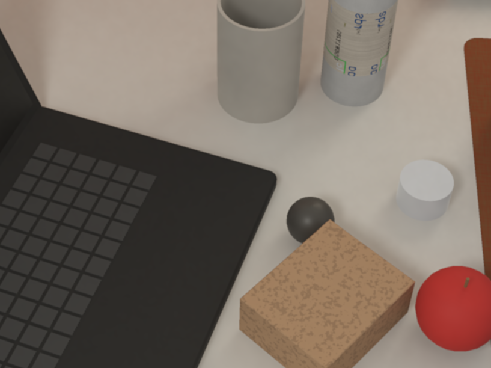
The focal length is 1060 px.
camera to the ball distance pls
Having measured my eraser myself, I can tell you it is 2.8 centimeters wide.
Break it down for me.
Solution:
Physical span ~ 3.8 cm
Edge pixels: (288, 229), (327, 203)
Apparent span = sqrt((327 - 288)**2 + (229 - 203)**2) = 47 px
Depth = focal length * physical span / apparent span = 1060 * 3.8 / 47 = 85.7 cm
